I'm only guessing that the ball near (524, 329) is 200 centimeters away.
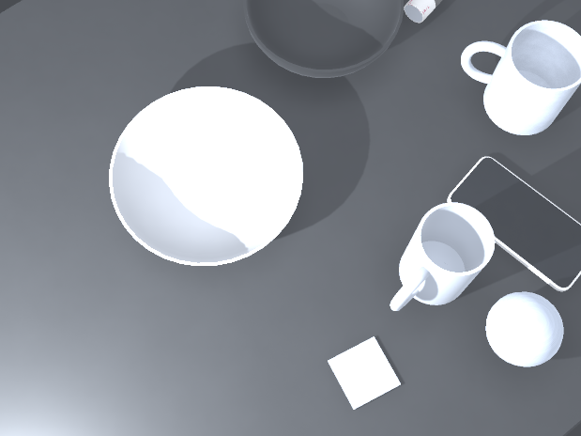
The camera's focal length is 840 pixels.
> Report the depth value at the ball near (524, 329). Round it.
~74 centimeters
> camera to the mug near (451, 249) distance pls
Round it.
~83 centimeters
